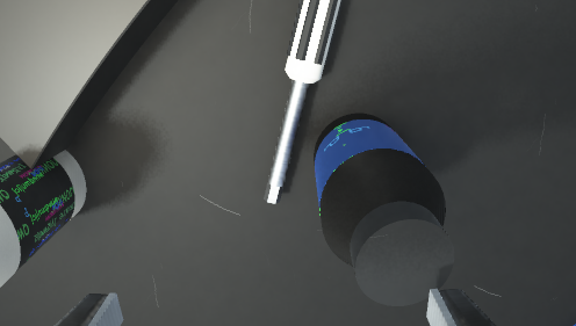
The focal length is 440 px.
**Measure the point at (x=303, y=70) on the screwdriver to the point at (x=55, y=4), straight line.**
117 millimetres

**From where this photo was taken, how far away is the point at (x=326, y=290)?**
253 millimetres

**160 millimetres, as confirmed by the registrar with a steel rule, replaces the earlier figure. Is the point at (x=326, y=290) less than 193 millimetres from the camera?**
yes

